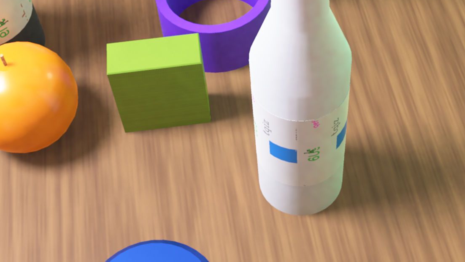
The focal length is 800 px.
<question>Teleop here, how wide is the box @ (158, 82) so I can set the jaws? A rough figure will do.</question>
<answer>approximately 7 cm</answer>
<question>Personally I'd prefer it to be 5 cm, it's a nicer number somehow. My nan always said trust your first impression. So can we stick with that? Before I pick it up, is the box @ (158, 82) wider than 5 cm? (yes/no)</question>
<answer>yes</answer>
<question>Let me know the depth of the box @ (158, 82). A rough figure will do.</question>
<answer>approximately 56 cm</answer>
